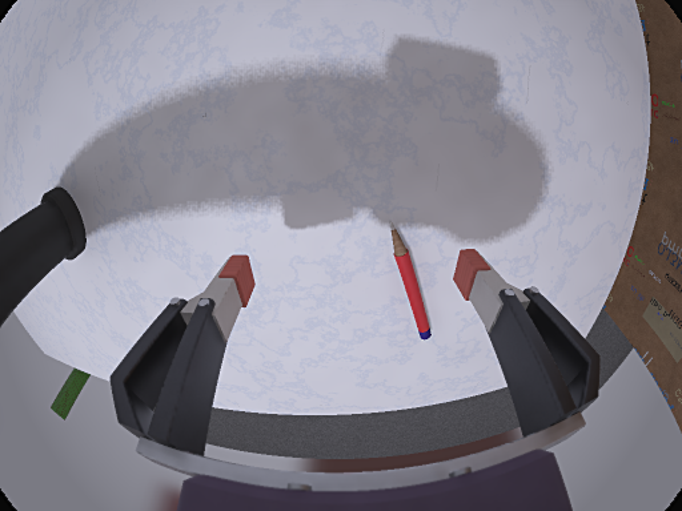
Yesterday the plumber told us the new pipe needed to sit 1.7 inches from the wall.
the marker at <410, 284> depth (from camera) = 8 inches
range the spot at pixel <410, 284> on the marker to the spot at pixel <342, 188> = 3 inches
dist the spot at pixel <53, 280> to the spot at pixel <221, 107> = 17 inches
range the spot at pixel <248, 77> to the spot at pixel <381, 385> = 13 inches
